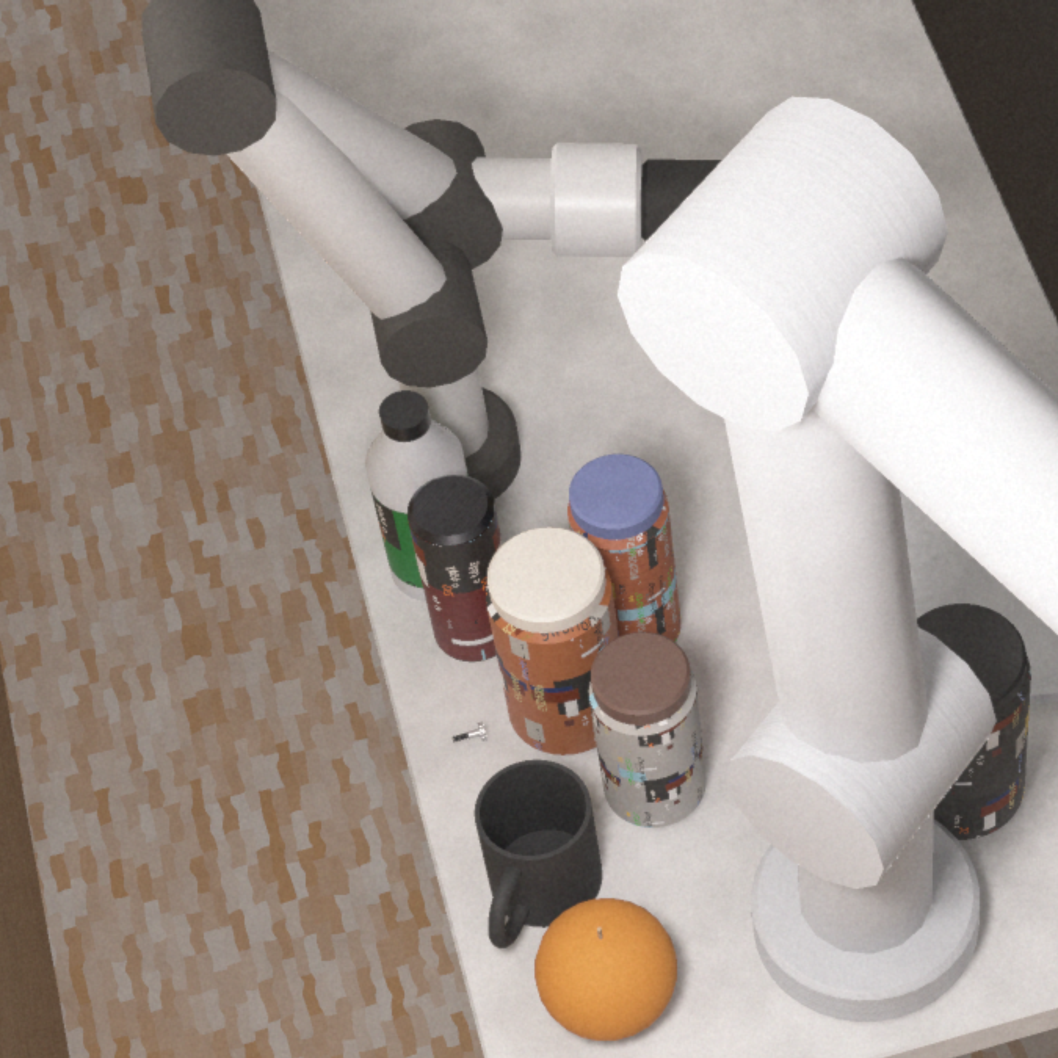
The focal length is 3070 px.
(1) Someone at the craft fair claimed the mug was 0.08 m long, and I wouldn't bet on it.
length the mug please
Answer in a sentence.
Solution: Along its longest axis, the mug measures 0.1 m.
